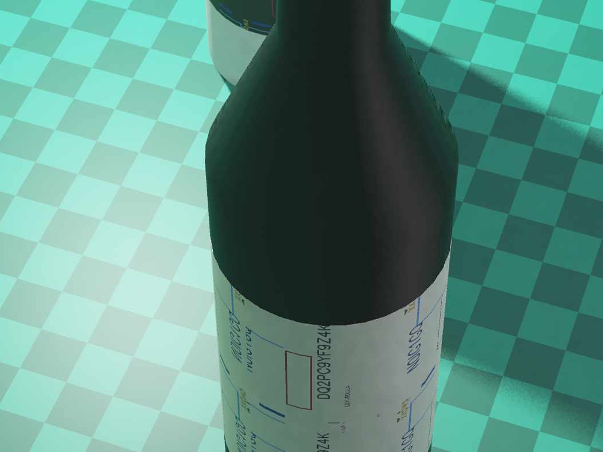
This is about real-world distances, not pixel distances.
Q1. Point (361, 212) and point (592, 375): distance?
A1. 23.3cm.

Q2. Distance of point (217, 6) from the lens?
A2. 78.1cm.

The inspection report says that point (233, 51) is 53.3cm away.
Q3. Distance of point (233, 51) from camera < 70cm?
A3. Yep.

